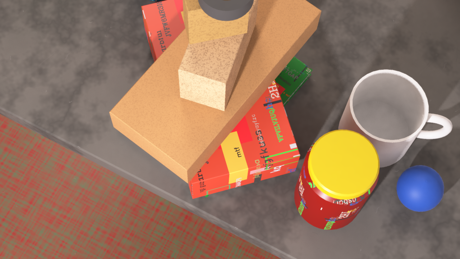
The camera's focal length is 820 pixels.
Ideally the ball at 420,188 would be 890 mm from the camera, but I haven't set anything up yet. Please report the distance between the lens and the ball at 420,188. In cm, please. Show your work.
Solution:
Real size ≈ 5.2 cm
Edge pixels: (403, 171), (436, 204)
Size in pixels = √((436 - 403)² + (204 - 171)²) = 47 px
Depth = focal length · real size / size in pixels = 820 · 5.2 / 47 = 90.7 cm
